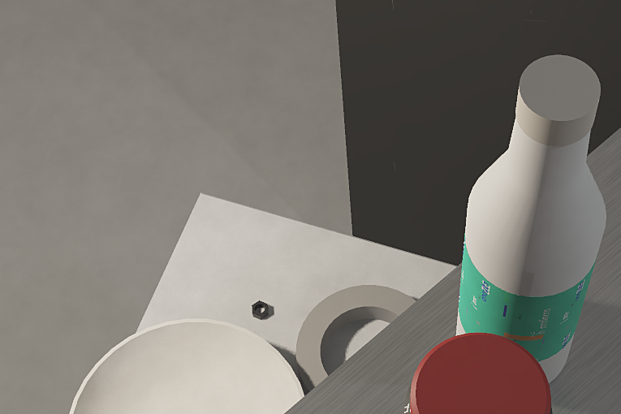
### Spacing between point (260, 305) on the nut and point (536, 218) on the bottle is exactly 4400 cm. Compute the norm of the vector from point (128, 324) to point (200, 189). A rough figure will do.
About 26 cm.

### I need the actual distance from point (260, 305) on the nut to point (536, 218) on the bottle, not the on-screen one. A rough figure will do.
That 4400 cm doesn't fit this picture. I'd estimate 54 cm.

